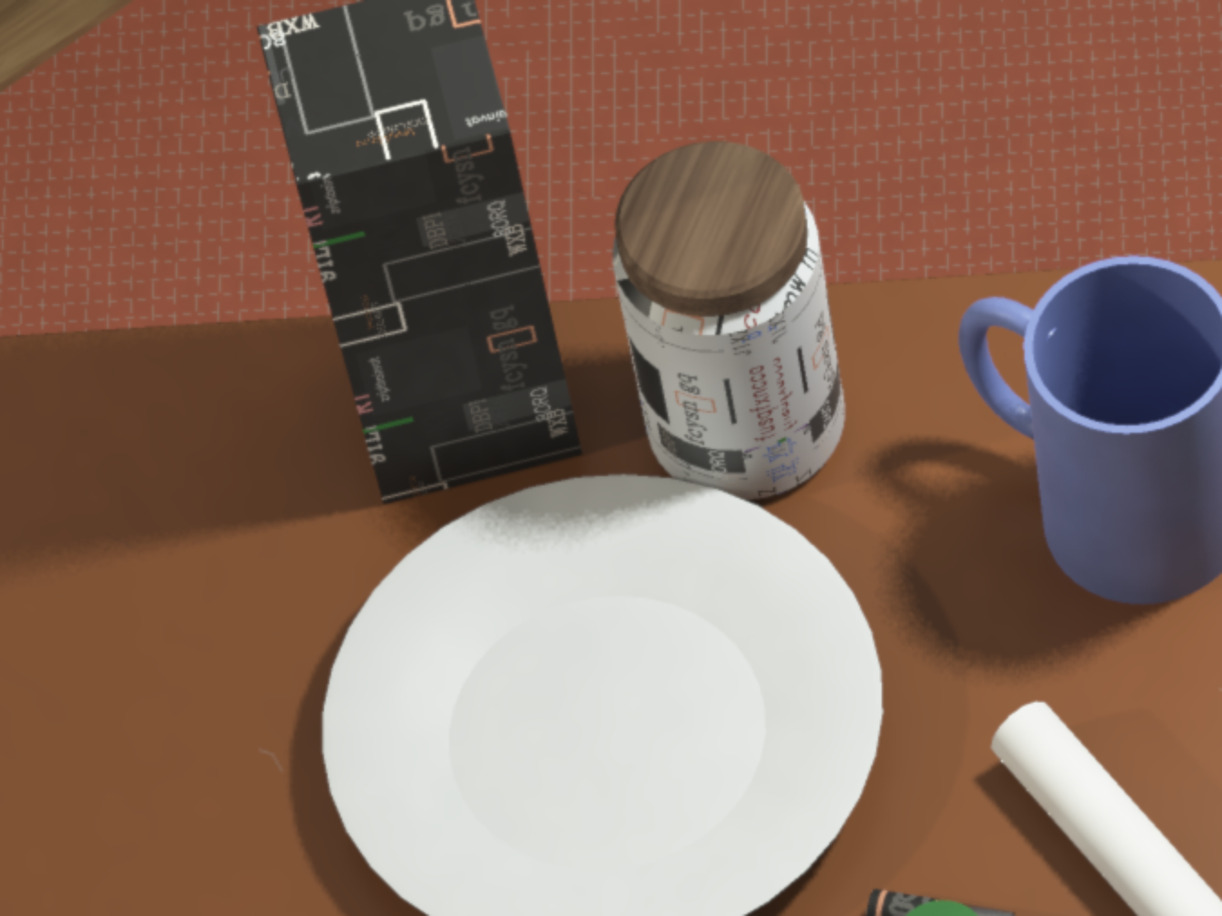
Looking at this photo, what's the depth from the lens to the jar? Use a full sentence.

Seen from the camera, the jar lies at a depth of 2.27 m.

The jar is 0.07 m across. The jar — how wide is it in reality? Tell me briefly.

For the jar, the width is 0.07 m.

